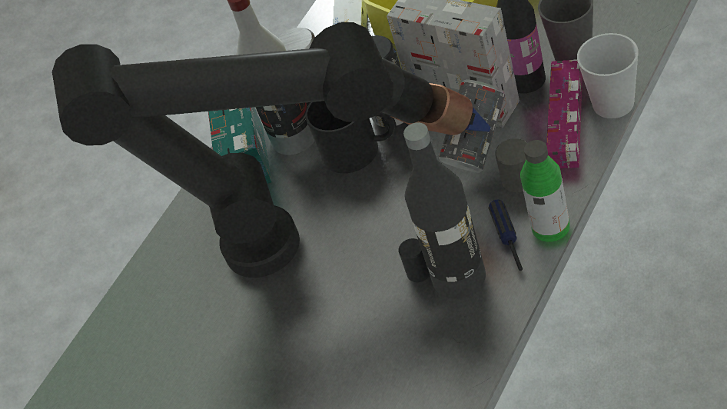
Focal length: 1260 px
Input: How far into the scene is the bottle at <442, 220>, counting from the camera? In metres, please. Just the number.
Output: 1.6
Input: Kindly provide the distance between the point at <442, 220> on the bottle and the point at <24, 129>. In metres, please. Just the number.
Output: 2.22
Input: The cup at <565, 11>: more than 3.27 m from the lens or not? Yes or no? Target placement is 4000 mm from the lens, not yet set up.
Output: No
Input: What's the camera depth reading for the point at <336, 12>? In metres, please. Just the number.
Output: 2.12
